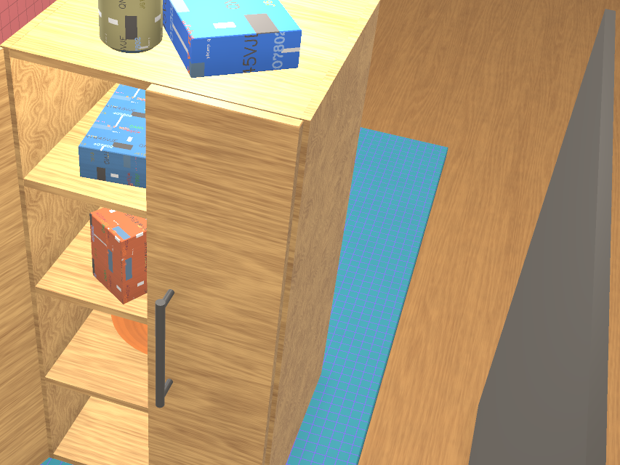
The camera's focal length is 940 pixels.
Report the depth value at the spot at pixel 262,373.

roughly 1077mm

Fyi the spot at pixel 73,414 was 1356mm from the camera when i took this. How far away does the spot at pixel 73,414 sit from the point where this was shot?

1356mm

